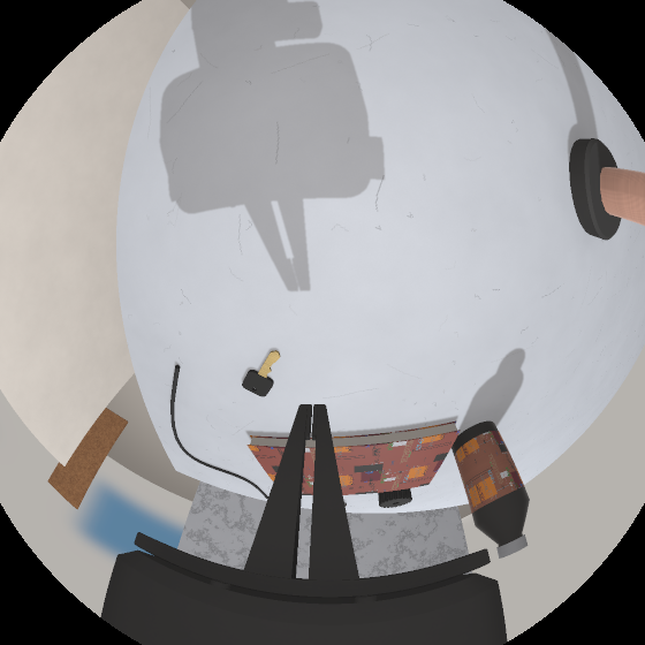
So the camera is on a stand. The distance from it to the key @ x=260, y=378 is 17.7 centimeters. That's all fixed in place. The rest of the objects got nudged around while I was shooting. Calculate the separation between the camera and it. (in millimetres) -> 177 millimetres.
